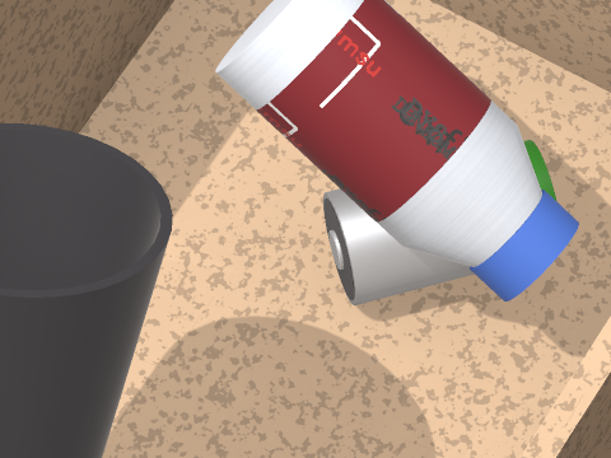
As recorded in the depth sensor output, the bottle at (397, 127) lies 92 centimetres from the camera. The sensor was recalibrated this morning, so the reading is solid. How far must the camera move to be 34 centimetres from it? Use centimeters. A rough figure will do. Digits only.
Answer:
58
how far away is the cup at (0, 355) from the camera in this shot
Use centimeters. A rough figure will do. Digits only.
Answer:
84
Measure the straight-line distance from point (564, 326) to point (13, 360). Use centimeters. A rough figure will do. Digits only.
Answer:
17
